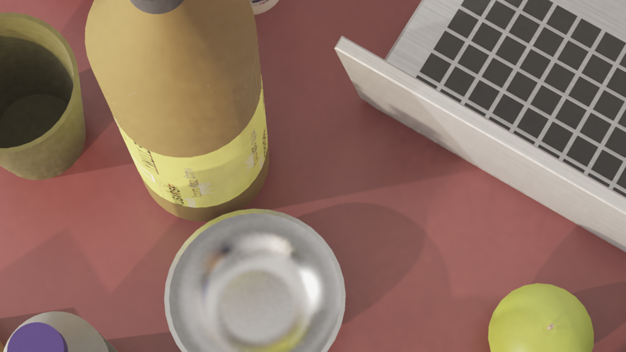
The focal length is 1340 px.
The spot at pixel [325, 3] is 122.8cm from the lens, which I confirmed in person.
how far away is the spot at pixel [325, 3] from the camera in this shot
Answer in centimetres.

122.8cm

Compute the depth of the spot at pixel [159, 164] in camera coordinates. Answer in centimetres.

roughly 100.7cm

